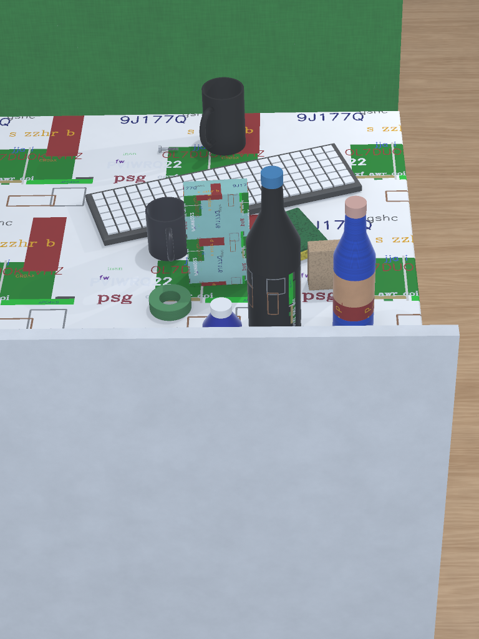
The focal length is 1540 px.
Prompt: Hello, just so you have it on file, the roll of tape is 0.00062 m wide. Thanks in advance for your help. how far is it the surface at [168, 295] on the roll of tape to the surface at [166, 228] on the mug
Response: 0.11 m

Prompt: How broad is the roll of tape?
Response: 0.00062 m can't be right. It looks like about 0.06 m.

